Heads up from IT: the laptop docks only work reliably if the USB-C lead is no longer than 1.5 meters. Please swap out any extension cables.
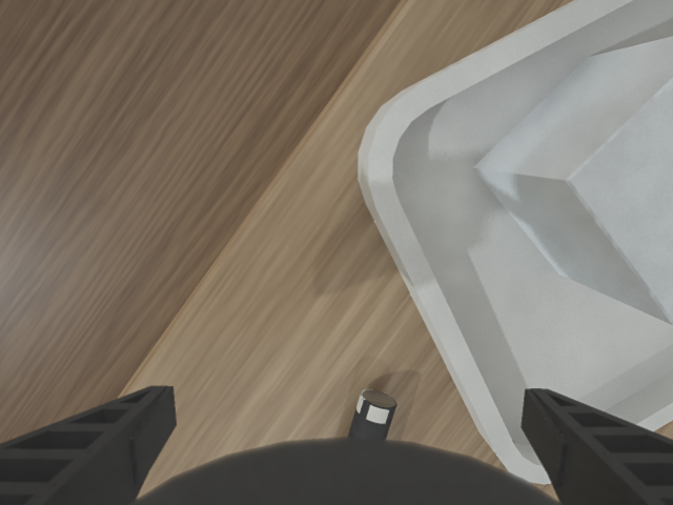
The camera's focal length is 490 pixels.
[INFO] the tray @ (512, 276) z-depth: 0.186 meters.
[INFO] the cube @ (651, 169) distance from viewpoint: 0.123 meters.
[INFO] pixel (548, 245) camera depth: 0.171 meters.
